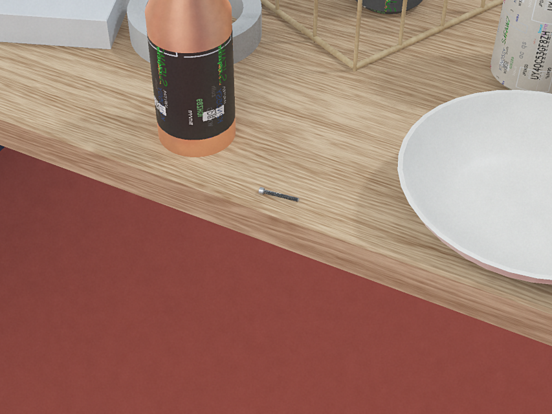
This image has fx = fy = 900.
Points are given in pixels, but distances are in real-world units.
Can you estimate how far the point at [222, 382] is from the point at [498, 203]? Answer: ~79.8 centimeters.
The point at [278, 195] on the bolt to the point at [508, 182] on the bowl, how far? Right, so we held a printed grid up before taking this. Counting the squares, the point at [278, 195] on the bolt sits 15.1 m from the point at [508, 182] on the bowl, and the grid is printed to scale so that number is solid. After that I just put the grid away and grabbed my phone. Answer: About 15.1 centimeters, going by the photo. Is 15.1 m a typo?
